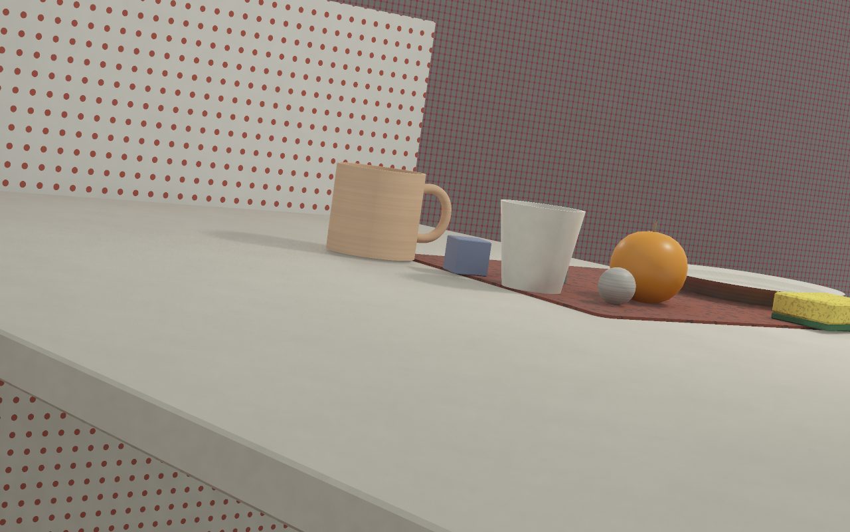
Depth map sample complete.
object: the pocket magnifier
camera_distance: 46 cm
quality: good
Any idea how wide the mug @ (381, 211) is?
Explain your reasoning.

Depth: about 142.3 cm
Edges: (384, 259), (396, 169)
Apparent size = sqrt((396 - 384)^2 + (259 - 169)^2) = 91 px
Focal length: about 1440 px
Actual size = depth * apparent size / focal length = 142.3 * 91 / 1440 = 9.0 cm
